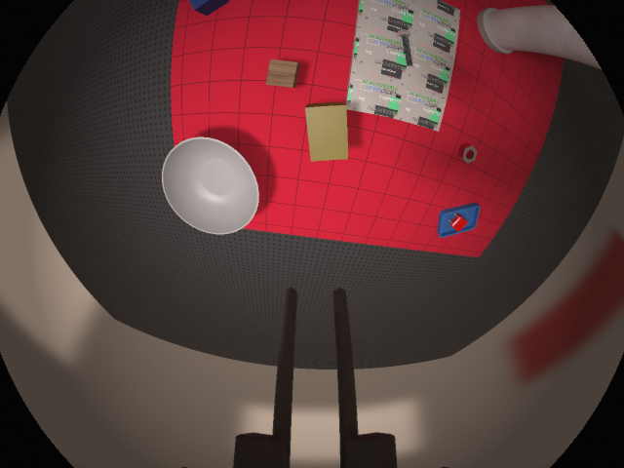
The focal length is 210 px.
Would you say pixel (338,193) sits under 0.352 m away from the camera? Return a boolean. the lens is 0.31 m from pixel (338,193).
true
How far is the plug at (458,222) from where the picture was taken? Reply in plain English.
It's 0.32 m away.
